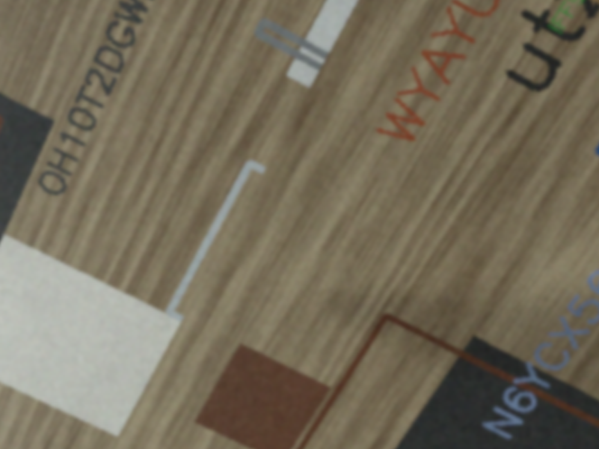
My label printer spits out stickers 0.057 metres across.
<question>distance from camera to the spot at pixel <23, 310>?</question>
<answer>about 0.214 metres</answer>
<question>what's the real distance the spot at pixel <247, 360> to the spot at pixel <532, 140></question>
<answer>about 0.111 metres</answer>
